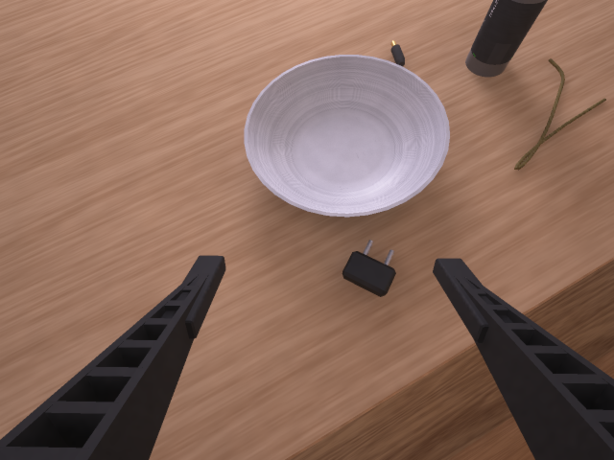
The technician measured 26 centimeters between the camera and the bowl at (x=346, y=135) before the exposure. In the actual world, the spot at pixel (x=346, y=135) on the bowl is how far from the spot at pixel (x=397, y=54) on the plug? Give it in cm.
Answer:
It comes to 10.7 centimeters.
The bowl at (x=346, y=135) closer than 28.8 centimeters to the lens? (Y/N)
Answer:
Y
